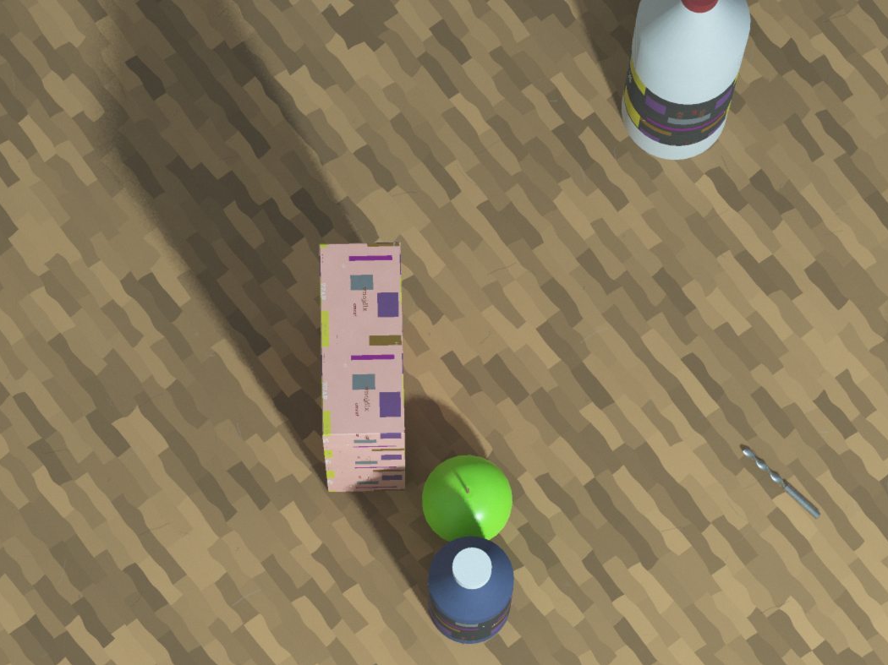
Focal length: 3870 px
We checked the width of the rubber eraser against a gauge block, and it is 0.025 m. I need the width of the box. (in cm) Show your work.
Distance ≈ 294.7 cm
Opposite edges: (322, 367), (403, 366)
Size in the image = √((403 − 322)² + (367 − 366)²) = 81 px
Actual size = distance × size in the image / focal length = 294.7 × 81 / 3870 = 6.2 cm
